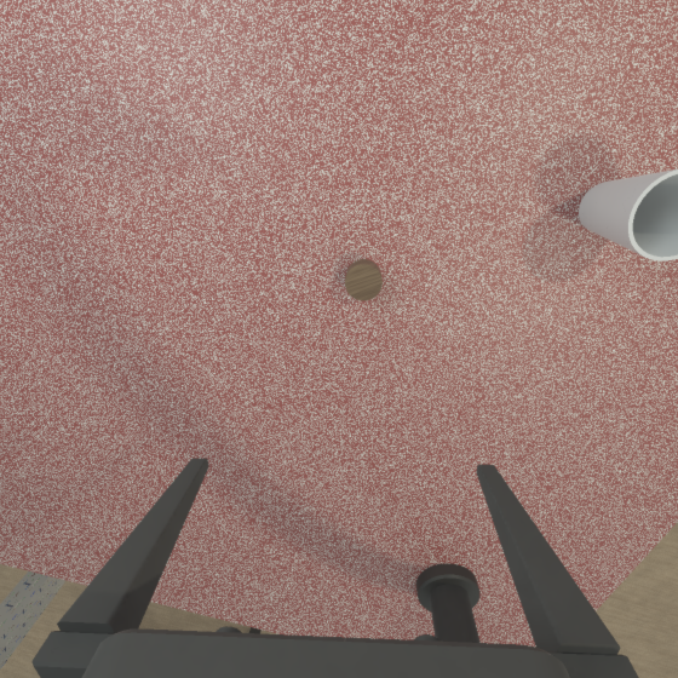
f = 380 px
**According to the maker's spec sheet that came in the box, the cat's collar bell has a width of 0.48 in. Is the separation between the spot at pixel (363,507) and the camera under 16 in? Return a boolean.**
False

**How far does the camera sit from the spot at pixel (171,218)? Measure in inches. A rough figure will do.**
15 in.

